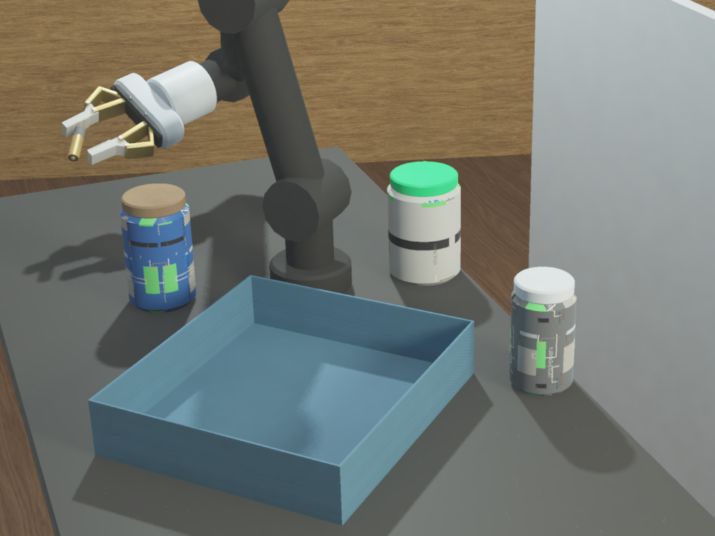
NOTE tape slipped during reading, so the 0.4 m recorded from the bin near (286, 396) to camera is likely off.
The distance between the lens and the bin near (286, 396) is 1.5 m.
